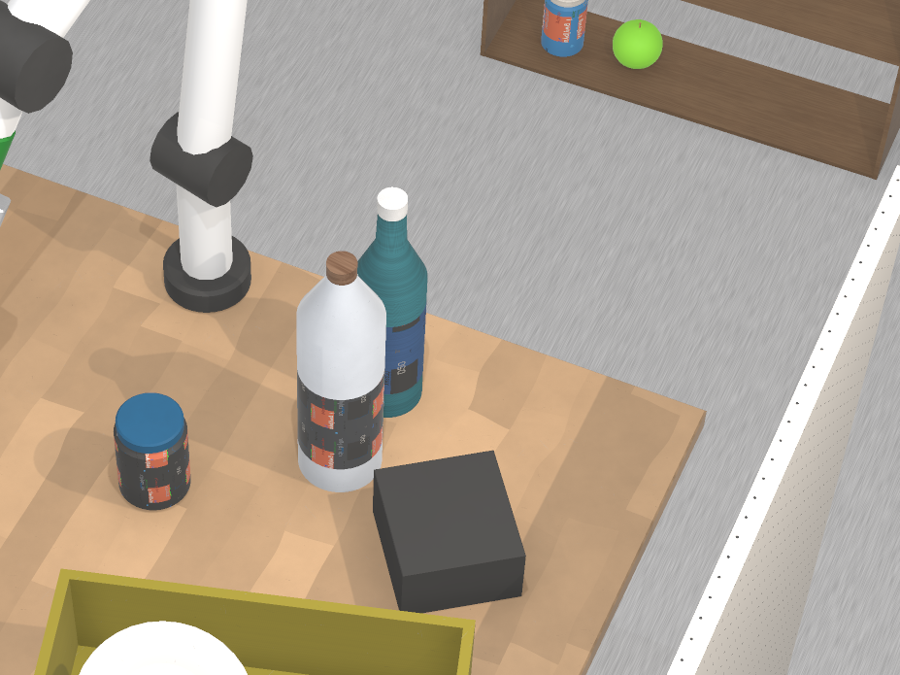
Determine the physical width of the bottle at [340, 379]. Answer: 0.09 m.
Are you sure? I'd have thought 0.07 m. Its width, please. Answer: 0.09 m.
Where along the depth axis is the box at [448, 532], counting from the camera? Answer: 2.61 m.
